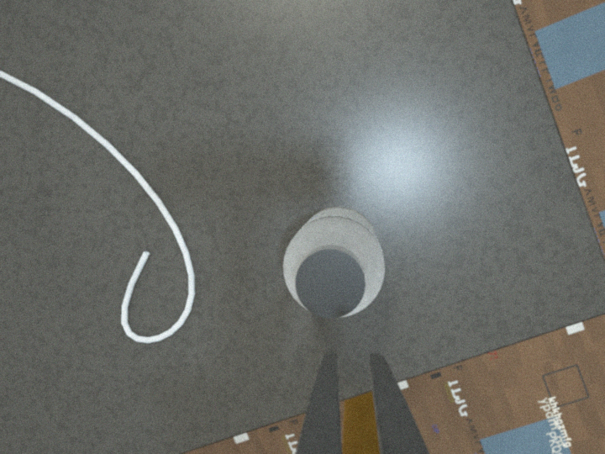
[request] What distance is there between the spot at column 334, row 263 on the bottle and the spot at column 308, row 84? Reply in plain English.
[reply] I get 0.147 m.
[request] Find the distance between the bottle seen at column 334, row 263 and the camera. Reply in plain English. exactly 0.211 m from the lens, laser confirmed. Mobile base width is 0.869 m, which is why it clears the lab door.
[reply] From what you told me, 0.211 m.
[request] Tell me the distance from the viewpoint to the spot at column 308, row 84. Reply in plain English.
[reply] 0.313 m.
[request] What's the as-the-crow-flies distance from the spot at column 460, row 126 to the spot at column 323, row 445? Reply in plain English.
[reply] Straight line: 0.245 m.
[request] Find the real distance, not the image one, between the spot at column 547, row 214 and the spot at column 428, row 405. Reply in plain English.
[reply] It comes to 0.814 m.
